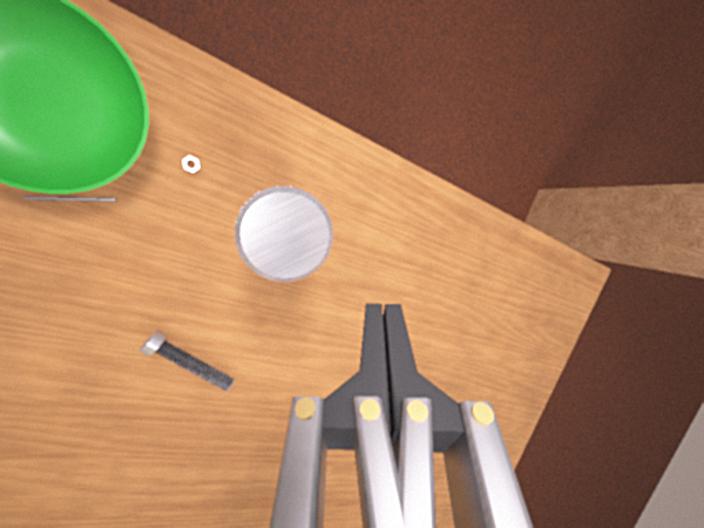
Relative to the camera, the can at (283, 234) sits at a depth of 0.182 m.
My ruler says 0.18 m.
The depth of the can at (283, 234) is 0.18 m.
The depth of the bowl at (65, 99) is 0.218 m.
